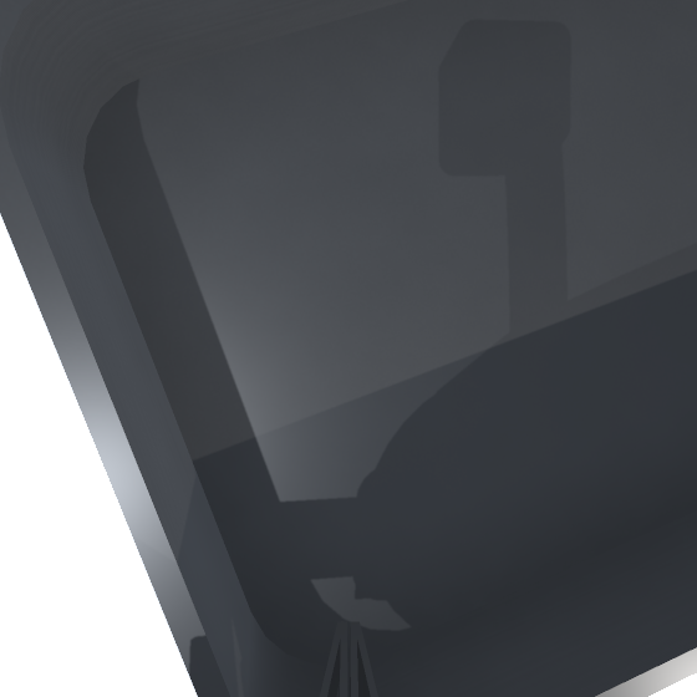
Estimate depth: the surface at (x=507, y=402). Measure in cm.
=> 17.5 cm
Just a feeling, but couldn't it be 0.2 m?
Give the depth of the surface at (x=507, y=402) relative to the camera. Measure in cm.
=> 17.5 cm
